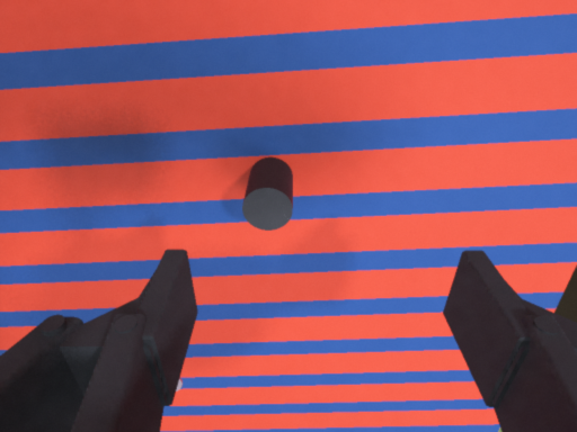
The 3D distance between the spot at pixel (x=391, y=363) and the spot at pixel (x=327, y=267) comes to 0.09 m.
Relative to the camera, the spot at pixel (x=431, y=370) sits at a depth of 0.23 m.
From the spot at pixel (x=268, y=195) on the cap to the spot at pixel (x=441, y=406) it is 0.22 m.
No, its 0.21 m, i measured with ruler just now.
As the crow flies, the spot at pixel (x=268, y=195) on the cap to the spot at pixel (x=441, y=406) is 0.21 m.
